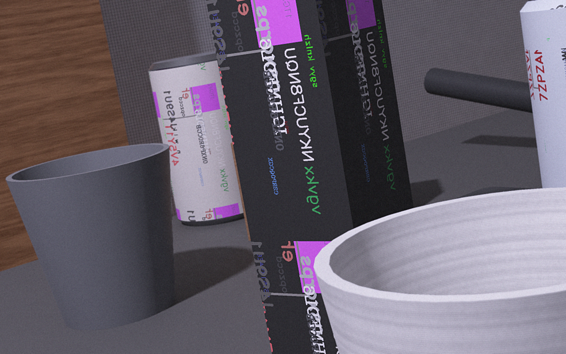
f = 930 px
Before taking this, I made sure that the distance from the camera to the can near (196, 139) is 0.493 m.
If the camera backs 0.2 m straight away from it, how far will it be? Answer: 0.693 m
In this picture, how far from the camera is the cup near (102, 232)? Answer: 0.345 m
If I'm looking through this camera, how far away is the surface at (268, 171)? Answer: 0.229 m
